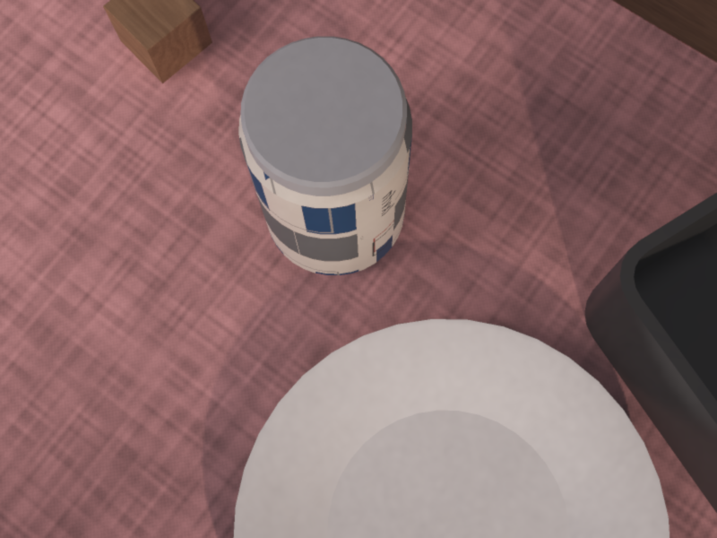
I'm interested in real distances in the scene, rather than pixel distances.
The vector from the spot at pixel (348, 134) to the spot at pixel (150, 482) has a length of 23.7 cm.
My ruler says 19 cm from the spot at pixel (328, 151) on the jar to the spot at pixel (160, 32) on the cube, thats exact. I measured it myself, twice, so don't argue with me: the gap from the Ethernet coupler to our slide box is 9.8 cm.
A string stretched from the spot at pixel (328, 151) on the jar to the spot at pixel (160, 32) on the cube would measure 19 cm.
